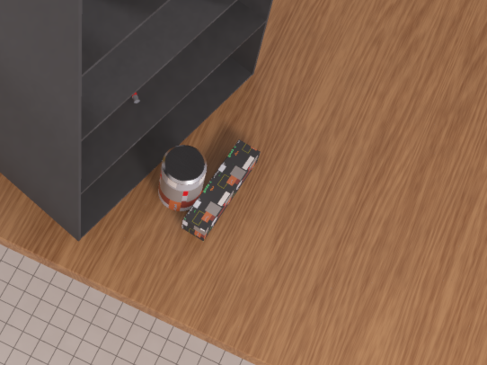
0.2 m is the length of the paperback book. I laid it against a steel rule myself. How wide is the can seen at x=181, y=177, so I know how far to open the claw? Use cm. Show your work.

Distance from the camera ≈ 177.1 cm
Edge pixels: (160, 175), (203, 181)
Size in pixels = √((203 − 160)² + (181 − 175)²) = 43 px
Focal length ≈ 1080 px
Actual size = distance from the camera × size in pixels ÷ focal length = 177.1 × 43 ÷ 1080 = 7.1 cm
